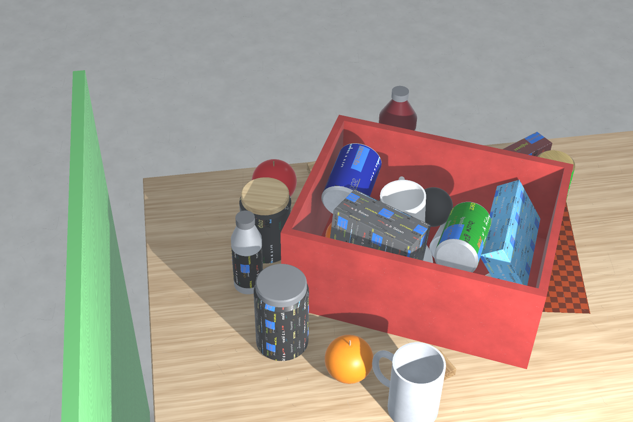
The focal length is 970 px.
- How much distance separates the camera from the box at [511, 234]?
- 1.52 meters
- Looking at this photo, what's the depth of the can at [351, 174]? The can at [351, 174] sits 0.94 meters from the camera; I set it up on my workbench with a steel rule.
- 0.94 meters
